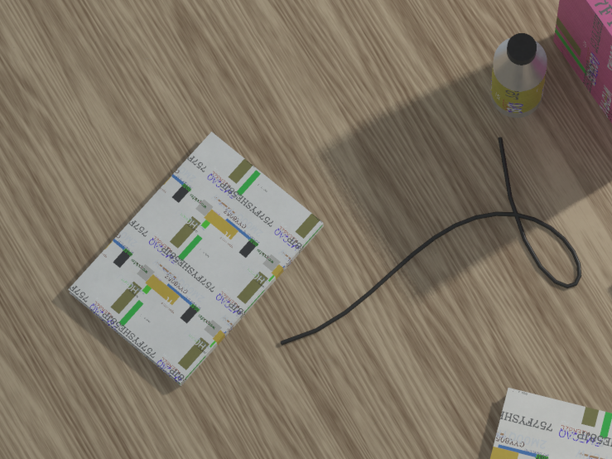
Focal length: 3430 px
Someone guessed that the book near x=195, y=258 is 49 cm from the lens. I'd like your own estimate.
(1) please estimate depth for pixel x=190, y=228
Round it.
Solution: 354 cm
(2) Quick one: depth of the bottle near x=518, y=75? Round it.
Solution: 348 cm
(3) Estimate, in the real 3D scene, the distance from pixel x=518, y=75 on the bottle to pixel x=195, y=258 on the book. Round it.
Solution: 38 cm
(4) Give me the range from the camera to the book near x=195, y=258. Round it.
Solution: 353 cm
